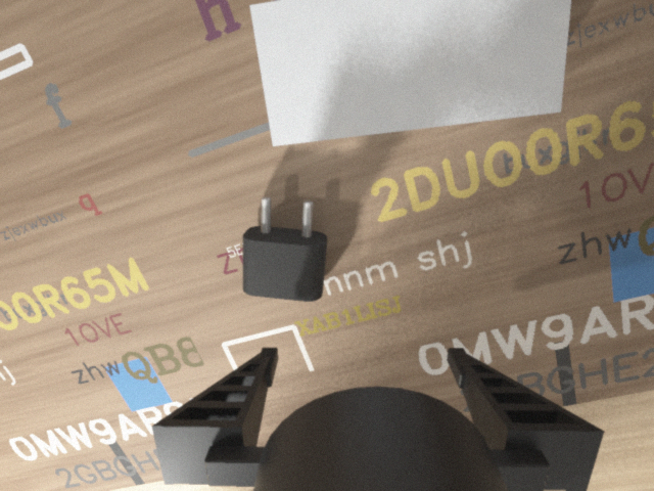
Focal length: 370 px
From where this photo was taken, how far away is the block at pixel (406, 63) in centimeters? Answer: About 11.6 cm
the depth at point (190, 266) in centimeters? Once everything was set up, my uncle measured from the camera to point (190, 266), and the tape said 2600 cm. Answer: About 19.1 cm, going by the photo. Is 2600 cm a typo?
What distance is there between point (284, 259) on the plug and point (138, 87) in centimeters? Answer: About 9.9 cm
